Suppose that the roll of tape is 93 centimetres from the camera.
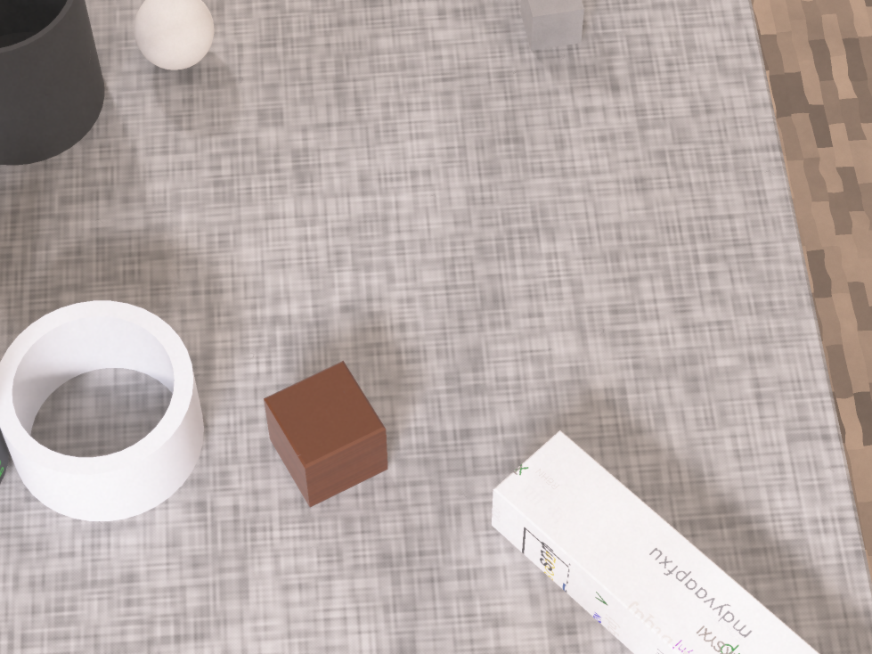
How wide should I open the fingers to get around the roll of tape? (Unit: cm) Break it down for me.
Distance ~ 93.0 cm (from the question)
Opposite edges: (5, 440), (194, 382)
Apparent size = sqrt((194 - 5)**2 + (440 - 382)**2) = 198 px
Focal length ~ 2020 px
Real size = distance * apparent size / focal length = 93.0 * 198 / 2020 = 9.1 cm
